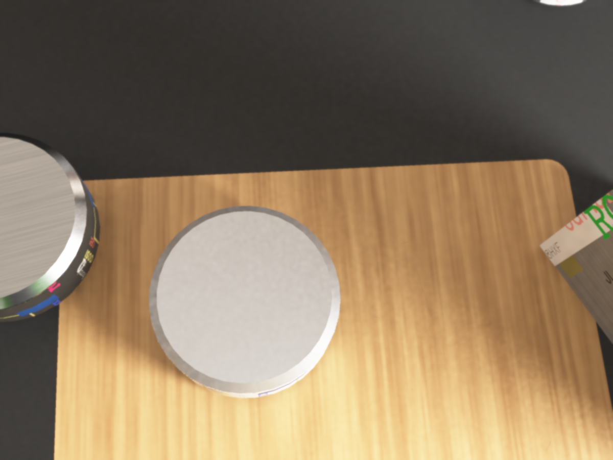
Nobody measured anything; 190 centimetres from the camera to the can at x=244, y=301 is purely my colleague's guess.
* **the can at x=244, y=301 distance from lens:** 31.2 centimetres
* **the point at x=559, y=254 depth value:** 35 centimetres
